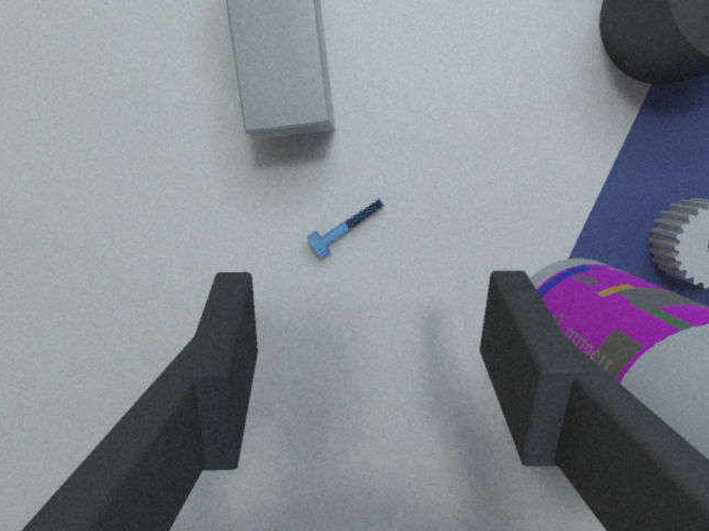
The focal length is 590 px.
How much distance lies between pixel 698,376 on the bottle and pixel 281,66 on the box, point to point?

5.9 in.

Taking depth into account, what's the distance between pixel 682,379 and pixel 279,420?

7.1 in.

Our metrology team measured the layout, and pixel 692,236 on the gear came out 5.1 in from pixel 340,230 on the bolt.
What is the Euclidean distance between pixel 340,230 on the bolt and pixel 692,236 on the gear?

5.1 in.

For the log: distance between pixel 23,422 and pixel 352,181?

7 in.

